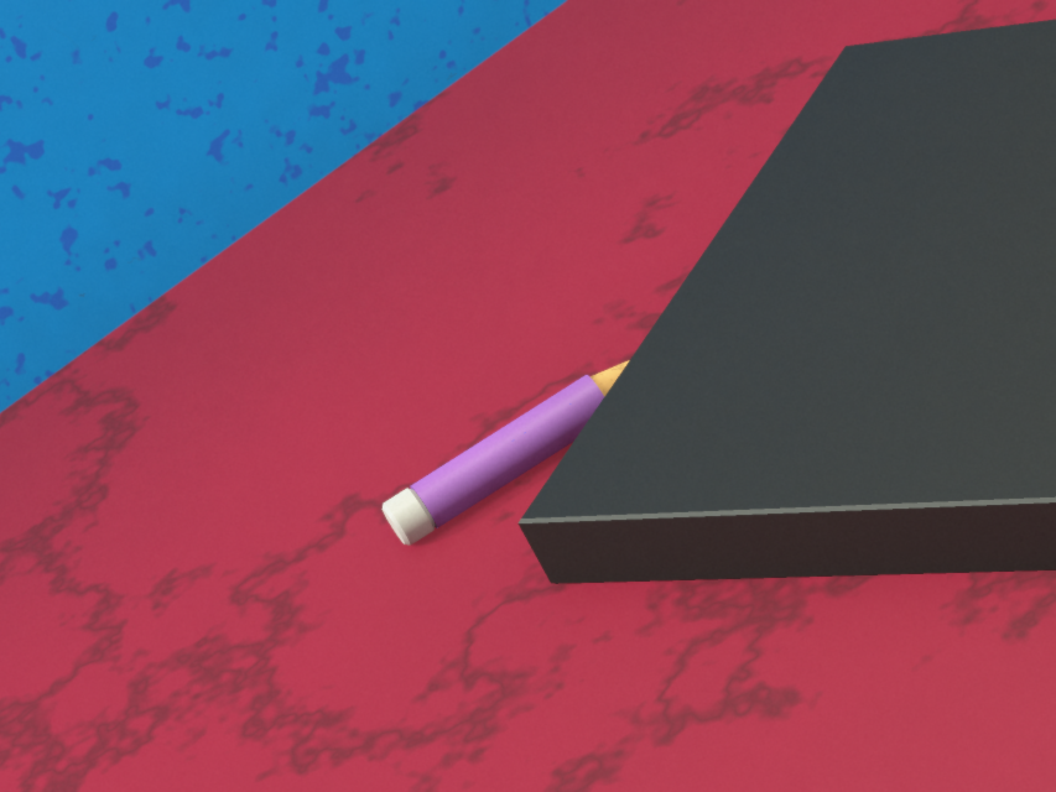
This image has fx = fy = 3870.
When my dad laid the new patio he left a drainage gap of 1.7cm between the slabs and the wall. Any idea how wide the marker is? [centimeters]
roughly 1.2 centimeters

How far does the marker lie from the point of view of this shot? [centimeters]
roughly 95.1 centimeters

